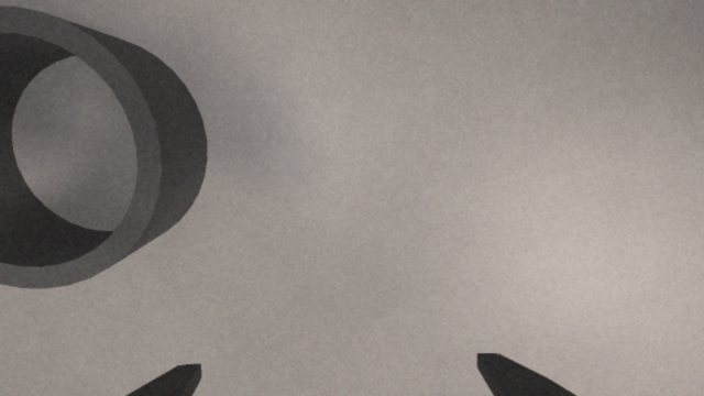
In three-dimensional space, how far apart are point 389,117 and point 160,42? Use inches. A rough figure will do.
Estimated: 4 in.
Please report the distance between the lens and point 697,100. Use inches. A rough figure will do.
Estimated at 7 in.
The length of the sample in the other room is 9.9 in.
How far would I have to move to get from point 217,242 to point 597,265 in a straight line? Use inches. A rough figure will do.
About 7 in.
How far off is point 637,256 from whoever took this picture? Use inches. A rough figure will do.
It's 8 in away.
